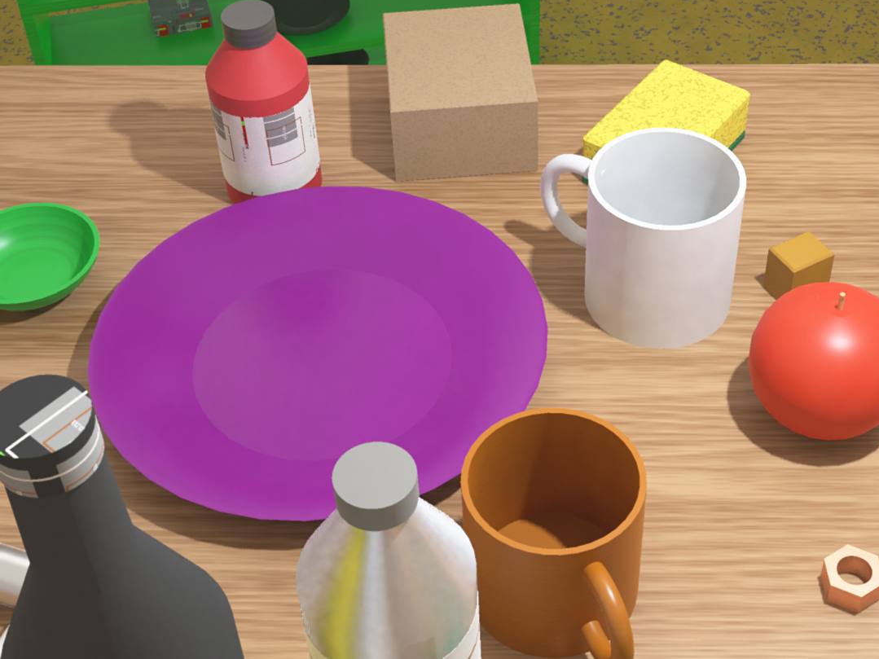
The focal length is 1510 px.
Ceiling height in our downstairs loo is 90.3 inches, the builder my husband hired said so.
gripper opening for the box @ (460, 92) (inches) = 3.5
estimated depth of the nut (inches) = 28.4
